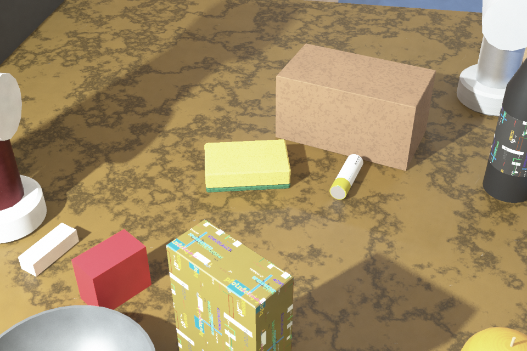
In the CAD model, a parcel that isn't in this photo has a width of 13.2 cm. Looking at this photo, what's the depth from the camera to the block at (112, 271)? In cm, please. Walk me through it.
Real span ≈ 7.8 cm
Edge pixels: (79, 292), (146, 253)
Span in pixels = √((146 - 79)² + (292 - 253)²) = 78 px
Focal length ≈ 680 px
Depth = focal length × real span / span in pixels = 680 × 7.8 / 78 = 68.0 cm
